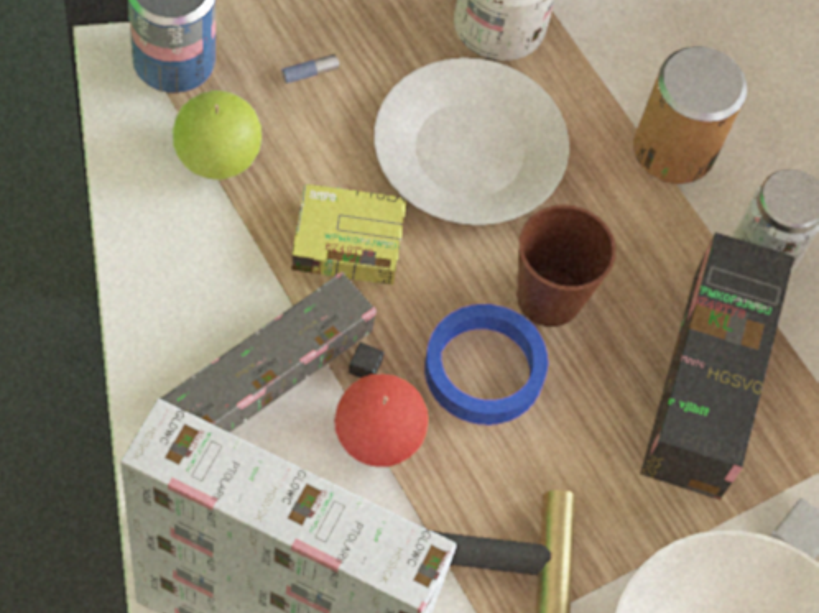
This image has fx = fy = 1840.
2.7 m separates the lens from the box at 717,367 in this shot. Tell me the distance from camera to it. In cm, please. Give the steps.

Depth = 270.0 cm (from the question)
No estimate is needed, so the answer is 270.0 cm.
